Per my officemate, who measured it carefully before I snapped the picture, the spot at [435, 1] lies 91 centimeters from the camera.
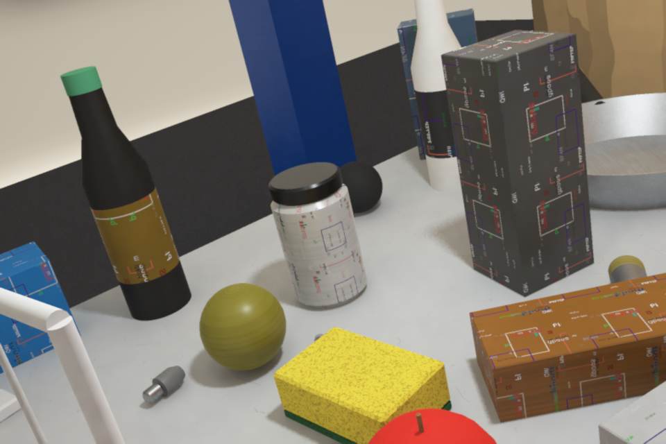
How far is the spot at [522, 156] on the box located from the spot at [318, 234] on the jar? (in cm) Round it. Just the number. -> 22
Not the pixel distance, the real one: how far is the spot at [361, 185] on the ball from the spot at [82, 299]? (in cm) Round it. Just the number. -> 292
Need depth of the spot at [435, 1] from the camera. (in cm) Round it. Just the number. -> 91
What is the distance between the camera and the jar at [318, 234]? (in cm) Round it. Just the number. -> 73
